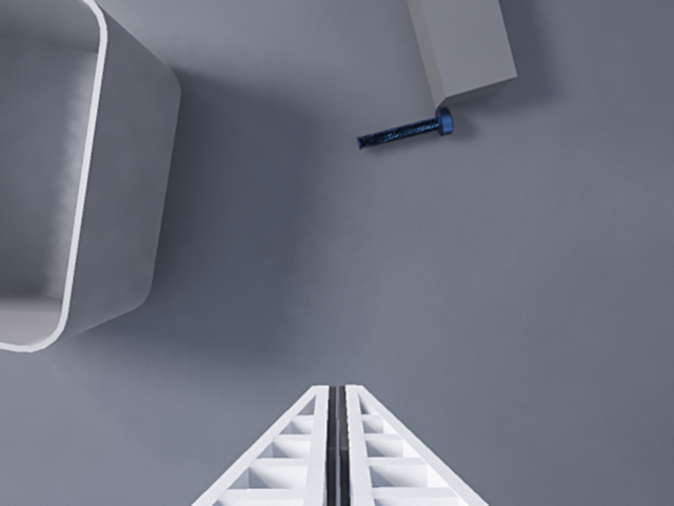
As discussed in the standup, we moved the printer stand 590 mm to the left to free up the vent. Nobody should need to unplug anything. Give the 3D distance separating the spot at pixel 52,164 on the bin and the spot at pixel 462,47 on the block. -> Around 236 mm
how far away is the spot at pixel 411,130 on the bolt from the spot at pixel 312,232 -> Around 80 mm
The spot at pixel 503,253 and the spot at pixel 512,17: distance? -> Around 134 mm
